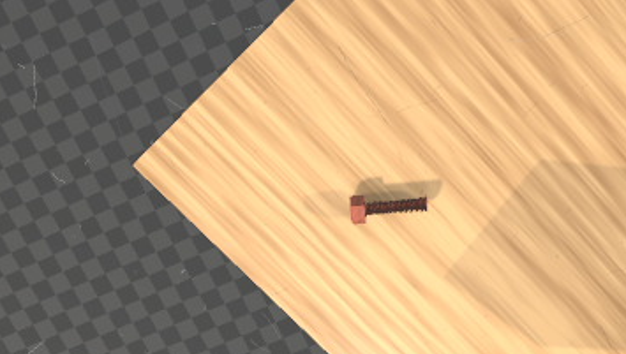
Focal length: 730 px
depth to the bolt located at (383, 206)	35 cm
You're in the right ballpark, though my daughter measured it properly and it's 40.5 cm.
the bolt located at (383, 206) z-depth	40.5 cm
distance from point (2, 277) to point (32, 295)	2 cm
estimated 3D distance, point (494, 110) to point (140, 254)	22.1 cm
